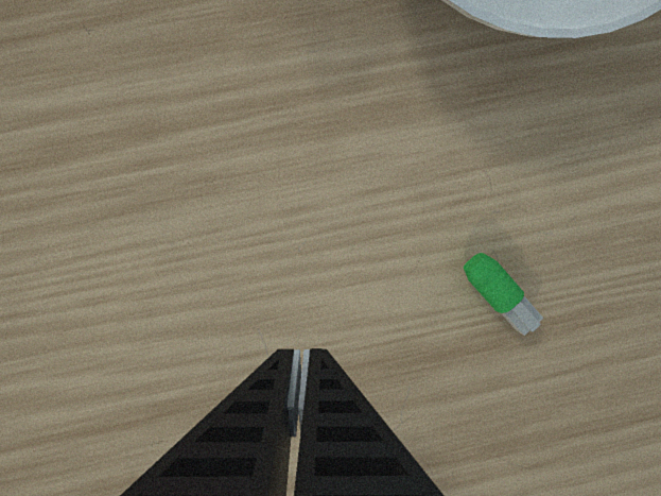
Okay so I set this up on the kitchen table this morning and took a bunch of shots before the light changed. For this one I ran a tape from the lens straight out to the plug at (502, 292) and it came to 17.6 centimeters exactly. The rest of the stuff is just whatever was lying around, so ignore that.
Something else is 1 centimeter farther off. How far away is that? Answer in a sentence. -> That would be 18.6 centimeters.
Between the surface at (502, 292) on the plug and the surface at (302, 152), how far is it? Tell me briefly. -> 10.6 centimeters
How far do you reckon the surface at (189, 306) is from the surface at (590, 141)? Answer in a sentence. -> I get 19.7 centimeters.
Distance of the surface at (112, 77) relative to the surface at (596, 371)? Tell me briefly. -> 25.8 centimeters
